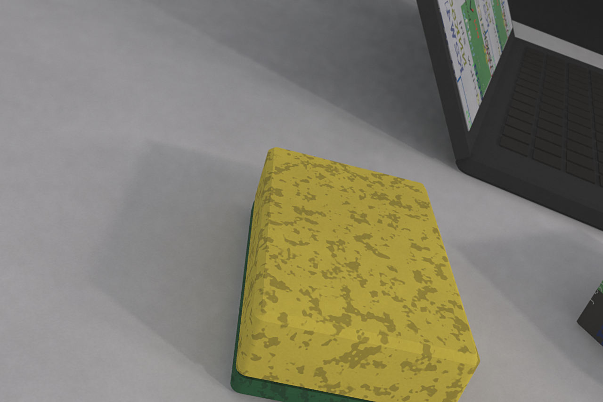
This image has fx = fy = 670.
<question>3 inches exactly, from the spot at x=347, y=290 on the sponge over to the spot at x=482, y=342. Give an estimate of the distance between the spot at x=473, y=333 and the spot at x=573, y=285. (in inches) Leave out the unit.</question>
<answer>3</answer>
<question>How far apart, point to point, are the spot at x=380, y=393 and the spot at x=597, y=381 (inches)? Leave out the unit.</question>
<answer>4</answer>
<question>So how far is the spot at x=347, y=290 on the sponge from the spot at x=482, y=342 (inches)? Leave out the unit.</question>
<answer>3</answer>
